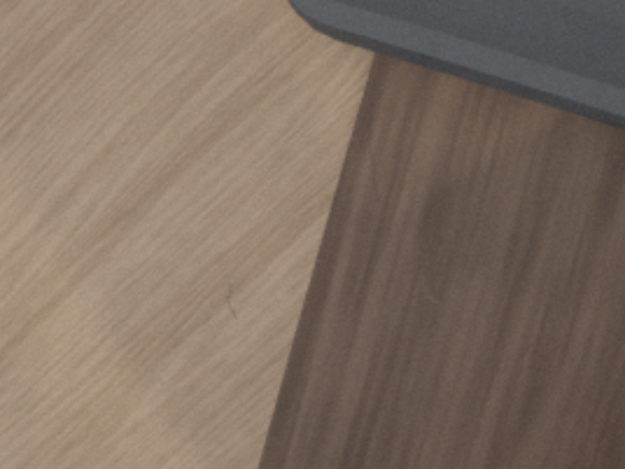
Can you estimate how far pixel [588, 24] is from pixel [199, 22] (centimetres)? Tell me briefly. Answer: 11.7 cm or so.
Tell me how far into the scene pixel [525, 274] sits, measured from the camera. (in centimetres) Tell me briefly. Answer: 25 cm or so.
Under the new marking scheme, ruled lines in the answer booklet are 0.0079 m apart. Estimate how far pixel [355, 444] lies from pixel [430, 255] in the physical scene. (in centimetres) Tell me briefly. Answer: About 5.9 cm, straight-line.
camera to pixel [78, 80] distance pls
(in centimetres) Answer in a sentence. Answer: I'd say 27.2 cm.
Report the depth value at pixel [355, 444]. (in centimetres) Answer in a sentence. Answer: It's roughly 25.7 cm from the lens.
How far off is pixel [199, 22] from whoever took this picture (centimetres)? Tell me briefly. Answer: 26.6 cm.
